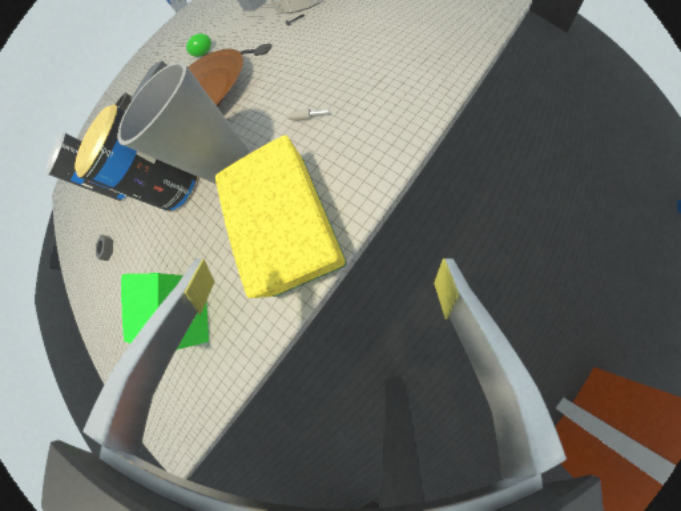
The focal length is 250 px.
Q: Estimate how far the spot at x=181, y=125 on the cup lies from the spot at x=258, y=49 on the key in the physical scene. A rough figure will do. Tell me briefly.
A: Straight line: 22 cm.
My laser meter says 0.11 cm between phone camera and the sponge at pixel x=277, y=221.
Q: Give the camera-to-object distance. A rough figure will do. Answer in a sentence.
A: About 15 cm, going by the photo. Is 0.11 cm a typo?
